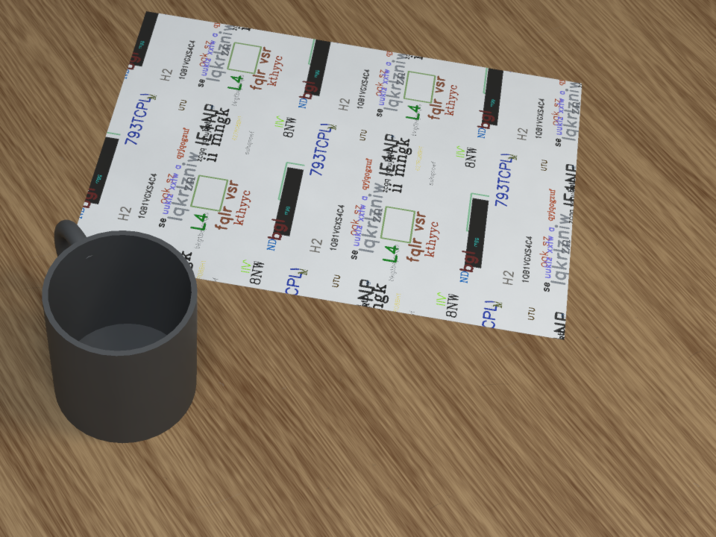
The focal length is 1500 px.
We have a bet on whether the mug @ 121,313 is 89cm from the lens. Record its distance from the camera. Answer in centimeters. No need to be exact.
85cm
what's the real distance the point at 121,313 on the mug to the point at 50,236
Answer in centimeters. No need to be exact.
8cm
